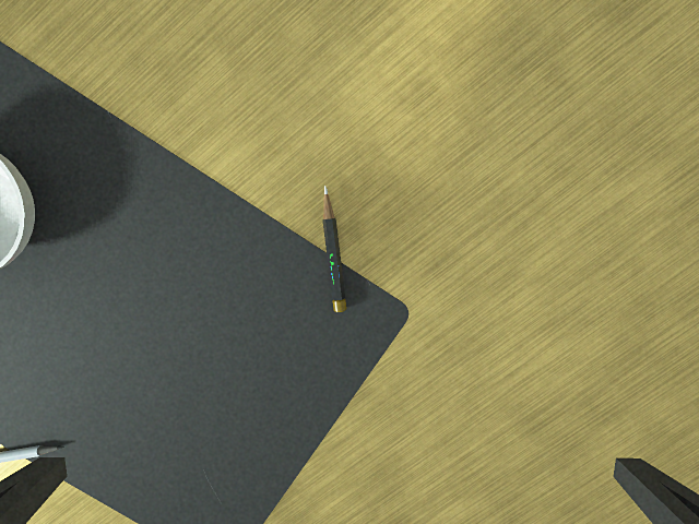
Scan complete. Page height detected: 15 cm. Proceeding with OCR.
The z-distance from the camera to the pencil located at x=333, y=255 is 31 cm.
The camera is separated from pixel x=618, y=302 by 33 cm.
